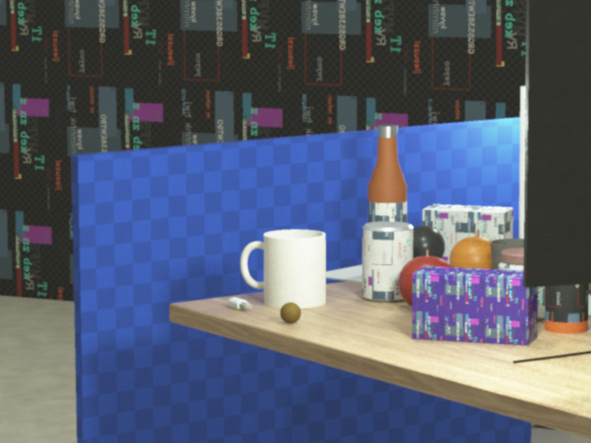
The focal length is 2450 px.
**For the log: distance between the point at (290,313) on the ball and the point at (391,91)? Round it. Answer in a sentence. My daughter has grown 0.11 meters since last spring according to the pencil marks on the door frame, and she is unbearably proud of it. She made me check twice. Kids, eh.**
Taking depth into account, the point at (290,313) on the ball and the point at (391,91) are 3.4 meters apart.

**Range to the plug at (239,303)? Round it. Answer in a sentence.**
The distance between the lens and the plug at (239,303) is 3.5 meters.

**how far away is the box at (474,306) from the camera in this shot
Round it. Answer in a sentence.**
Relative to the camera, the box at (474,306) sits at a depth of 3.3 meters.

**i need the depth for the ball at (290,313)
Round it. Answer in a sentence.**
The ball at (290,313) sits 3.4 meters from the camera.

